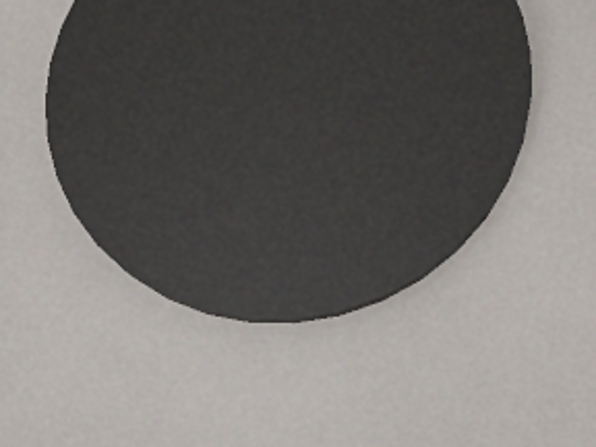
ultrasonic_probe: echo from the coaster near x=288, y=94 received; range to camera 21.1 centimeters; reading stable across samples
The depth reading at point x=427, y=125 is 20.4 centimeters.
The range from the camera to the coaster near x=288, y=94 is 21.1 centimeters.
